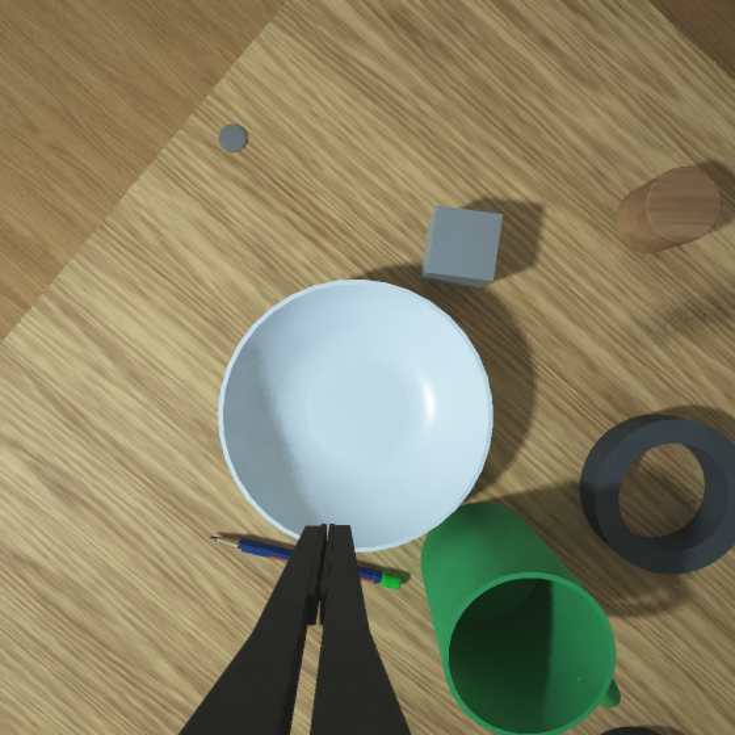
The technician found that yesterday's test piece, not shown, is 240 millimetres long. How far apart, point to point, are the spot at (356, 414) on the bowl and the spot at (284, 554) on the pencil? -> 115 millimetres
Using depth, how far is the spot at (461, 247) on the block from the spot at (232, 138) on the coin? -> 181 millimetres
